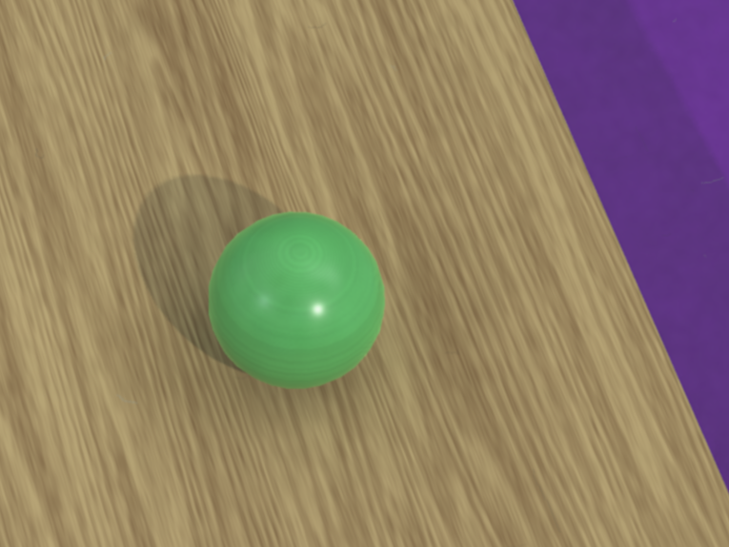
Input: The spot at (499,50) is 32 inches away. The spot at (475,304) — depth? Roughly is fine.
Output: approx. 30 inches
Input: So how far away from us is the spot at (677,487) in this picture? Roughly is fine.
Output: approx. 29 inches
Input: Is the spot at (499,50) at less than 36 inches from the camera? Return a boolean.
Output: true
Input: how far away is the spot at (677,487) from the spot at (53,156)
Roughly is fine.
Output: approx. 8 inches
